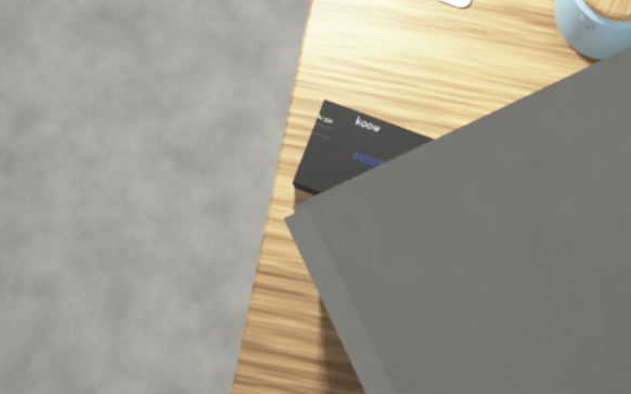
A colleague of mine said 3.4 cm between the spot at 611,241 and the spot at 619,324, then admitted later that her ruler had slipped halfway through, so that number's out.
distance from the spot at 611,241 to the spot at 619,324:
4.2 cm
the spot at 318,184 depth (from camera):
128 cm
